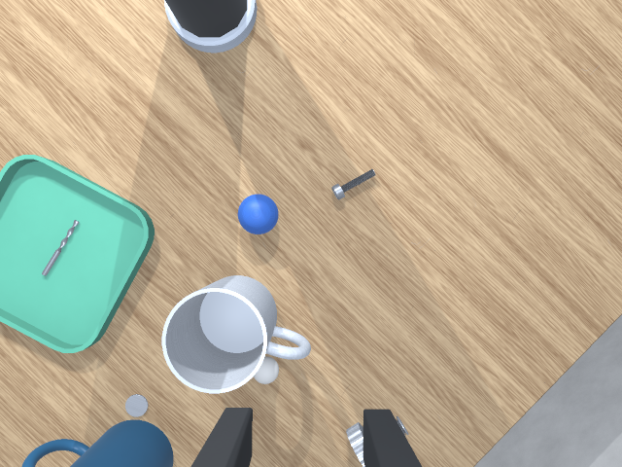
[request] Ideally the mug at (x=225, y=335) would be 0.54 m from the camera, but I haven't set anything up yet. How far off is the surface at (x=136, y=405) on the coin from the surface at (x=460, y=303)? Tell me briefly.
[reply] Approximately 0.35 m.
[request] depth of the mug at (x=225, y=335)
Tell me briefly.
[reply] Around 0.45 m.
